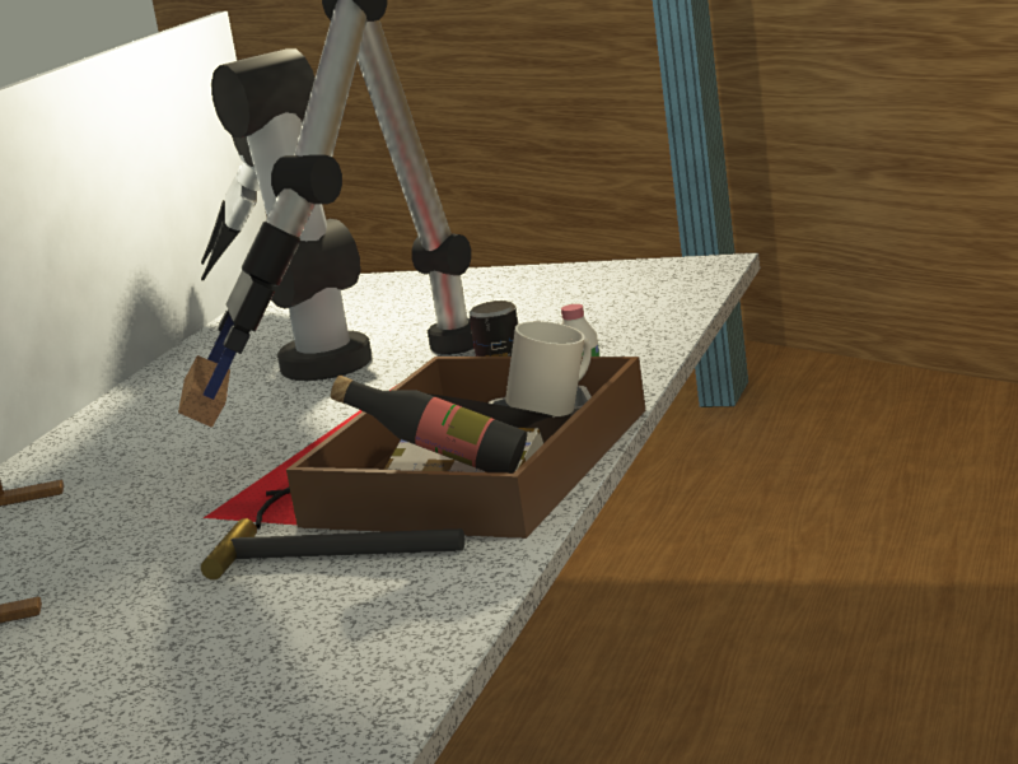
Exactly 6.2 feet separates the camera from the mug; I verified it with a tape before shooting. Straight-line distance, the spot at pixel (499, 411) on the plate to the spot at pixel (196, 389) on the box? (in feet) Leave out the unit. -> 1.2
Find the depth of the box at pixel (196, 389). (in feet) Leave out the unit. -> 6.4
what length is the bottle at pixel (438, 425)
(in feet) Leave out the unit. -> 0.7
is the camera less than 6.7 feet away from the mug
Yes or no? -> Yes.
